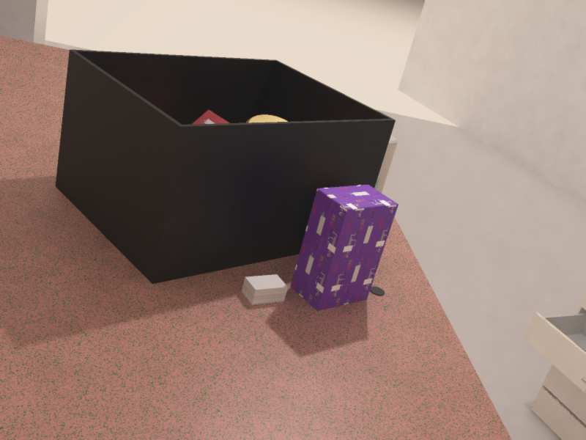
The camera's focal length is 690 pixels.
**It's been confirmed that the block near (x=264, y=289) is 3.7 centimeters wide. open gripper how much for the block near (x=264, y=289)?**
3.7 centimeters

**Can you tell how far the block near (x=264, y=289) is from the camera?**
about 91.5 centimeters

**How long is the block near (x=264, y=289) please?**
about 6.1 centimeters

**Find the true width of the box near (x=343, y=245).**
about 11.4 centimeters

